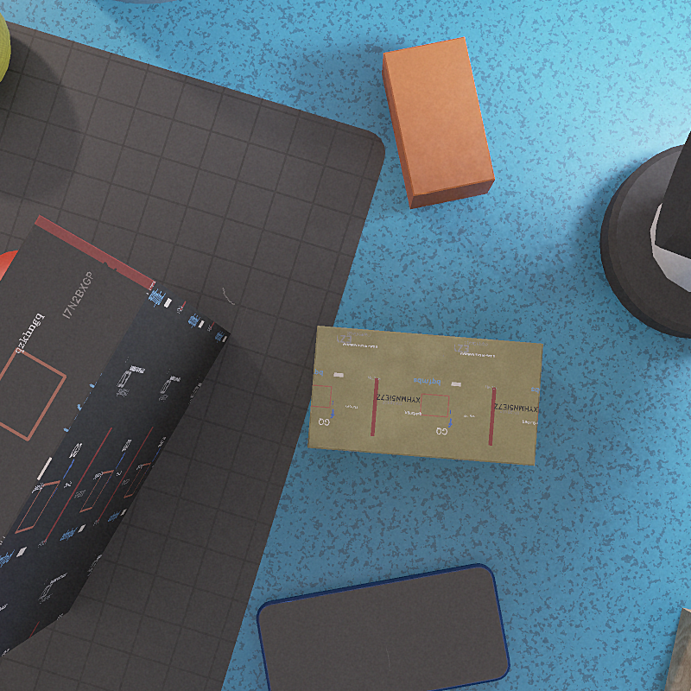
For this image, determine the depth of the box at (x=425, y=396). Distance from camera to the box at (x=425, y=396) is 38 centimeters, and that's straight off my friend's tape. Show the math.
Depth ≈ 38.0 cm (given)
So the depth is 38.0 cm.
